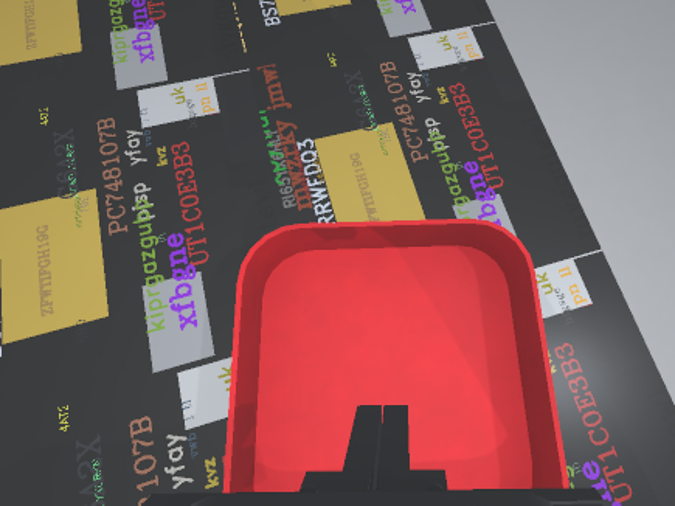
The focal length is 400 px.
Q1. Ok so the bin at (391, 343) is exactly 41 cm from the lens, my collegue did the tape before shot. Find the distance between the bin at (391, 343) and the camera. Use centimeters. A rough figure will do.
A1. 41 cm

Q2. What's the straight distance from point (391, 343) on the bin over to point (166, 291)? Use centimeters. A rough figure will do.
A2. ~25 cm

